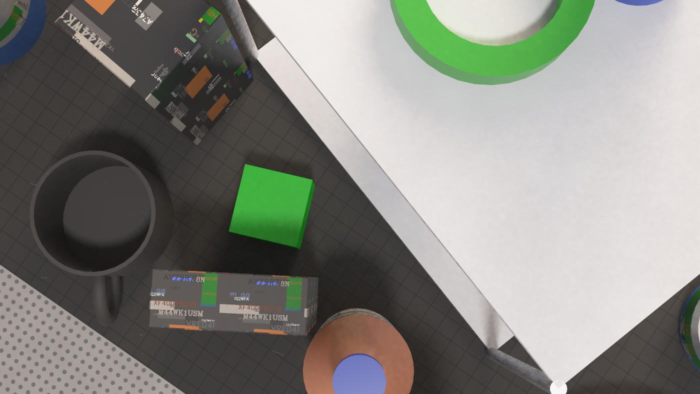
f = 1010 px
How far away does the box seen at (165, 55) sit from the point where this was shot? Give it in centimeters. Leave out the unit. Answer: 60
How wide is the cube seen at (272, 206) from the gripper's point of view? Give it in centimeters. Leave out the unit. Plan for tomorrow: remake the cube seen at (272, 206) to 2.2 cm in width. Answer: 5.3
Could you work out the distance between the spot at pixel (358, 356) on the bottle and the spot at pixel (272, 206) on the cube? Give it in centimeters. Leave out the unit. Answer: 20.7
